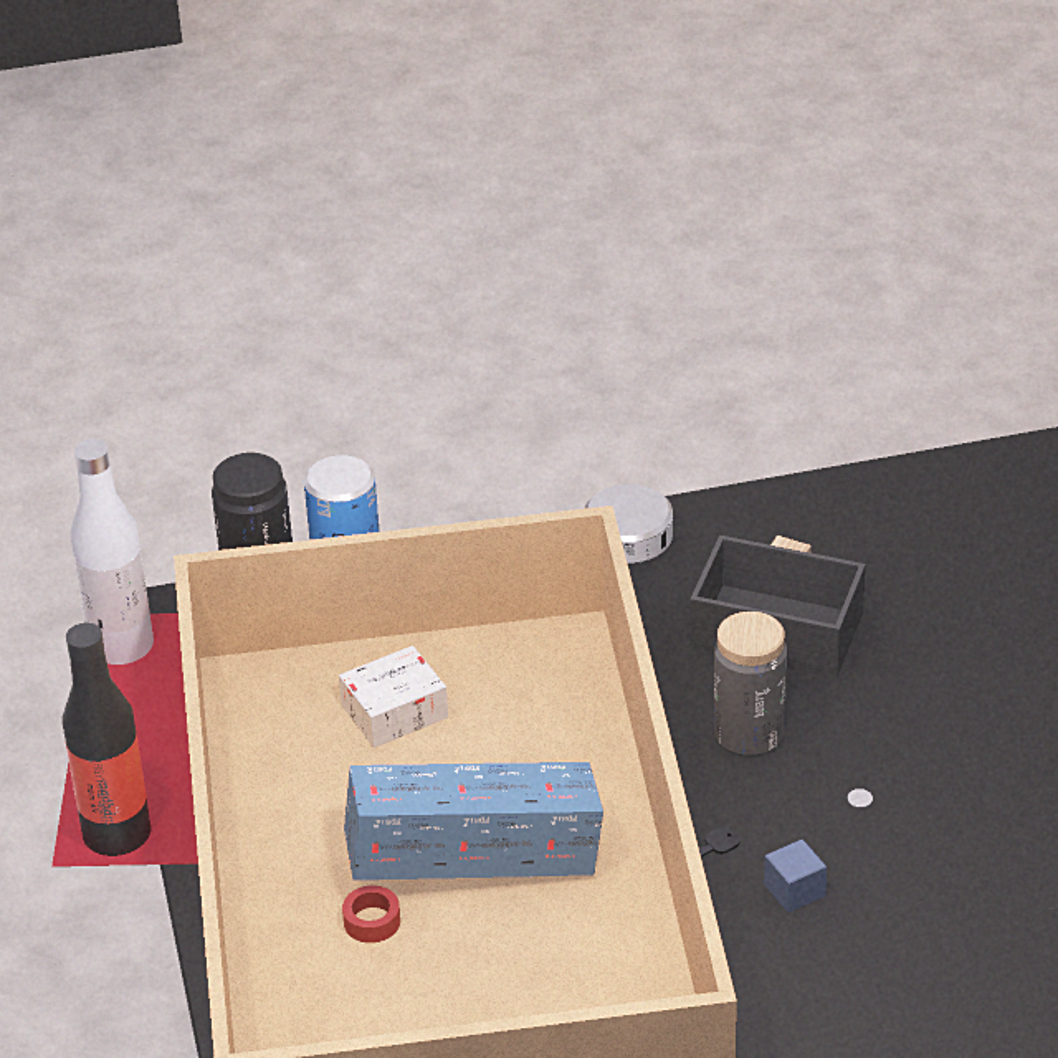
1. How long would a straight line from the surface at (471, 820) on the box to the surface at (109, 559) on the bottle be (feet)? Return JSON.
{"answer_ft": 1.5}
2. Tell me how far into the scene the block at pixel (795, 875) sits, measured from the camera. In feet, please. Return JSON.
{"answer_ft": 8.6}
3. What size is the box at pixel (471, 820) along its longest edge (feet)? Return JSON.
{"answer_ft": 0.7}
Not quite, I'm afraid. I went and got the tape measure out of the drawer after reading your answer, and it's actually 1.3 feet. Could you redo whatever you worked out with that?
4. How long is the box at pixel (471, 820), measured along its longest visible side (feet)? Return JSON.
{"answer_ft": 1.3}
